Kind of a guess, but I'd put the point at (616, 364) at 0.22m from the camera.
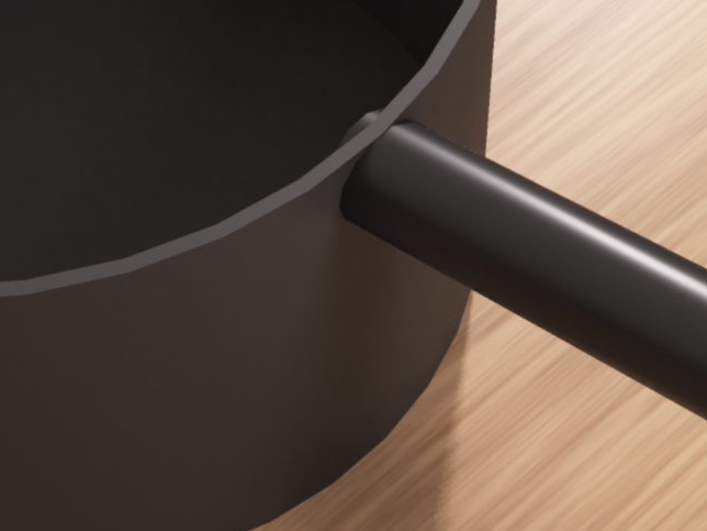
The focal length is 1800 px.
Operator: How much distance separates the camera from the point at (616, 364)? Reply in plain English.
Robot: 0.294m, roughly.
